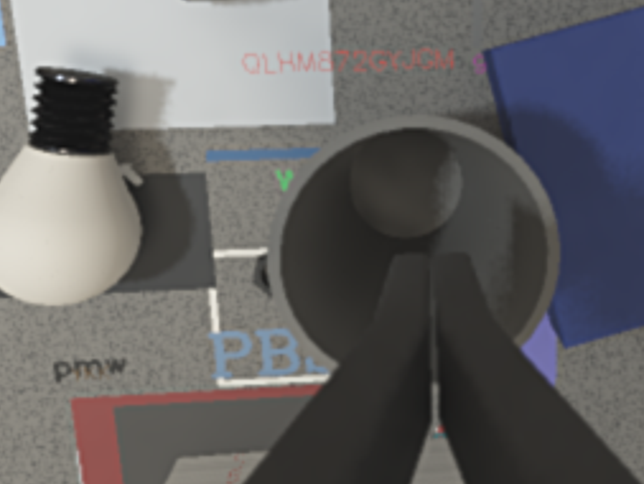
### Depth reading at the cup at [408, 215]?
Approx. 25.3 cm.

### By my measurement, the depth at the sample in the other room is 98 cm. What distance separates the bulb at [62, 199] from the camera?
Approx. 22.3 cm.

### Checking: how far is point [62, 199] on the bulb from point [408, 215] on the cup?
Approx. 12.1 cm.

